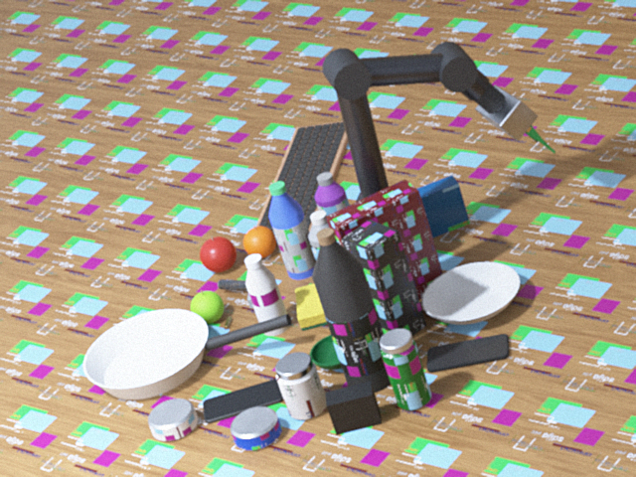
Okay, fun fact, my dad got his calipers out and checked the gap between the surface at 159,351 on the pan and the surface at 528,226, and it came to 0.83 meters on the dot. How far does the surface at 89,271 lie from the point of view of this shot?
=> 5.01 meters
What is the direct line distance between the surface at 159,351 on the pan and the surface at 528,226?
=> 0.83 meters
